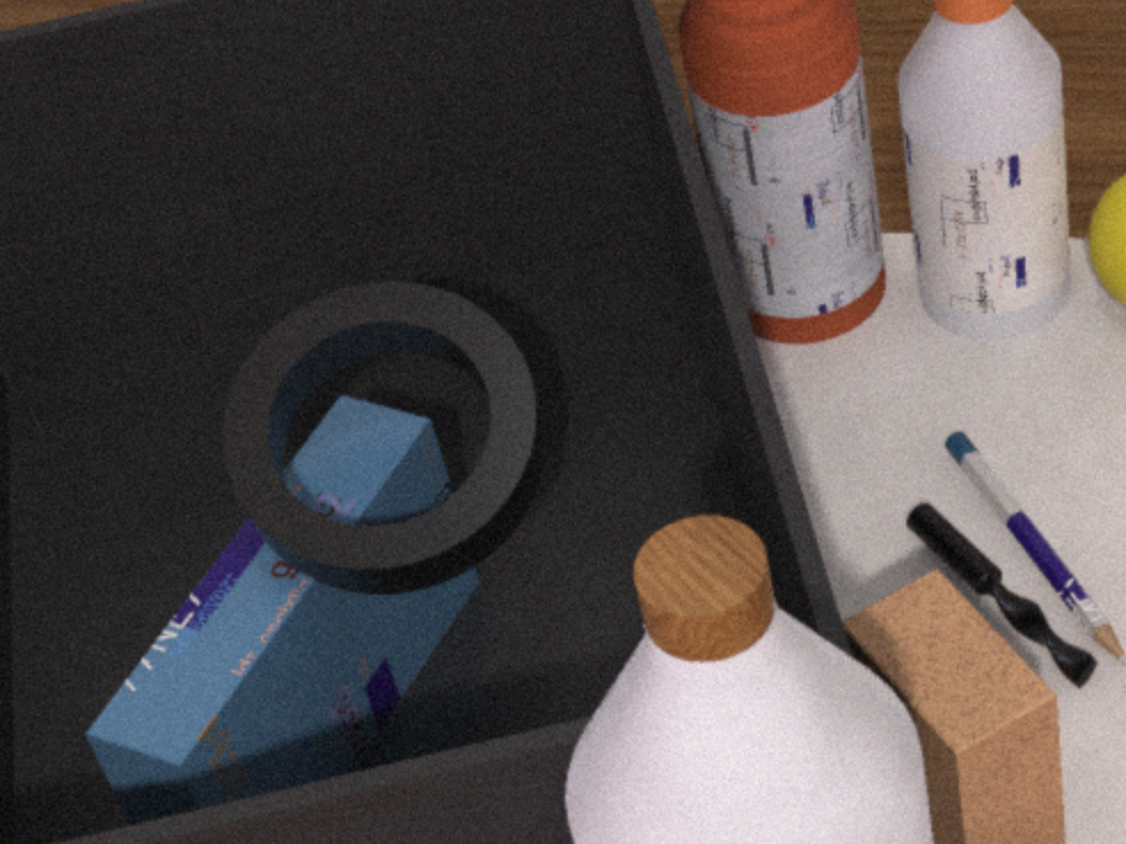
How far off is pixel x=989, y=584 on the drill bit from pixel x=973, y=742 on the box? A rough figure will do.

6 inches

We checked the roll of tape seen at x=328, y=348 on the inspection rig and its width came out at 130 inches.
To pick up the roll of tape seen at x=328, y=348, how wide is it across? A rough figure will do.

It looks closer to 4 inches, so I'd double-check that 130 inches.

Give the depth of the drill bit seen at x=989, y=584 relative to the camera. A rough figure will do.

38 inches

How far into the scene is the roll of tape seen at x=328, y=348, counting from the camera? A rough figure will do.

36 inches

